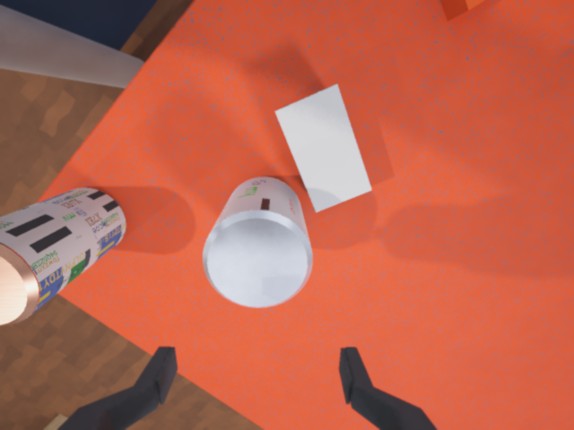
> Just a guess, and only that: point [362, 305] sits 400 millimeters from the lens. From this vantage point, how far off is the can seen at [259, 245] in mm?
188
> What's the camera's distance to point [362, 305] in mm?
338
